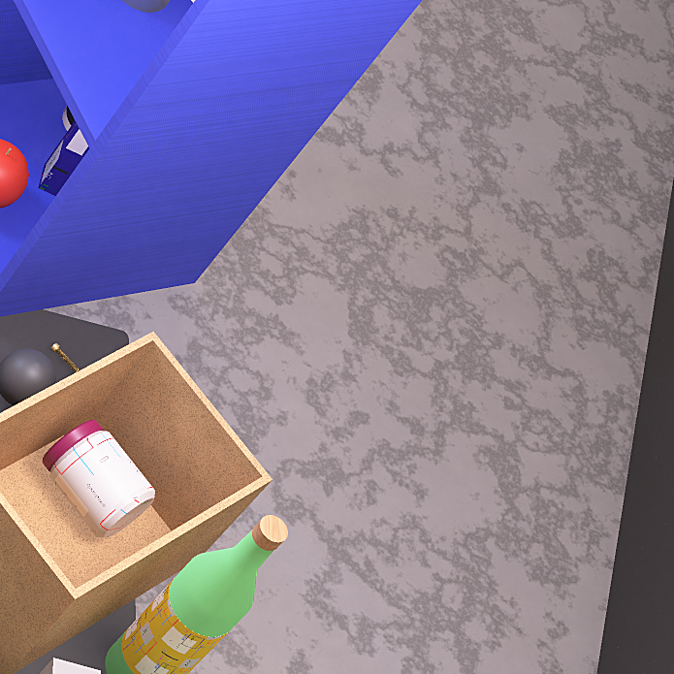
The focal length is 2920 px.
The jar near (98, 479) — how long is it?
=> approx. 0.4 ft
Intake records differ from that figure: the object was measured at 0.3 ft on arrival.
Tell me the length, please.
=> 0.3 ft
